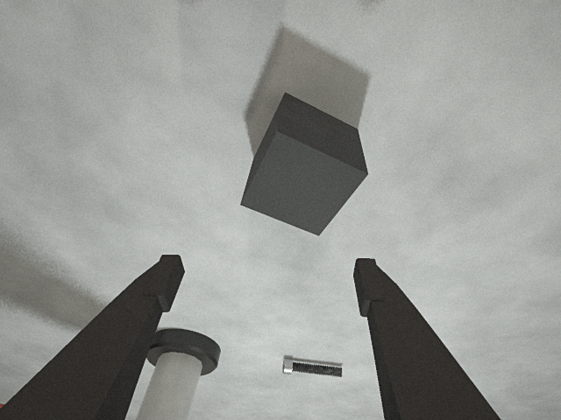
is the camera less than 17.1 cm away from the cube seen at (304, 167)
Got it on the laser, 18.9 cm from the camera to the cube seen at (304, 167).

no

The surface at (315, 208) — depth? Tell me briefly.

Depth: 20.9 cm.

